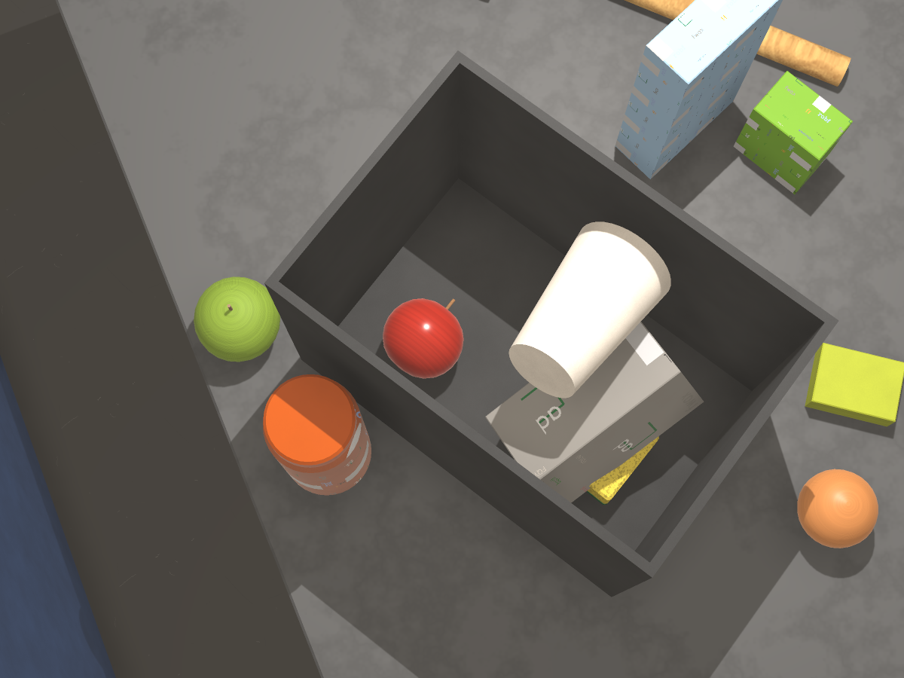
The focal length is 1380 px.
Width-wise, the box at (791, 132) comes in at 0.07 m.
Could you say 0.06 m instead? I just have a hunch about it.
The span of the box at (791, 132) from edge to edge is 0.07 m.
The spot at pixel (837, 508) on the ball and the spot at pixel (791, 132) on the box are 0.28 m apart.
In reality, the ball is 0.06 m wide.
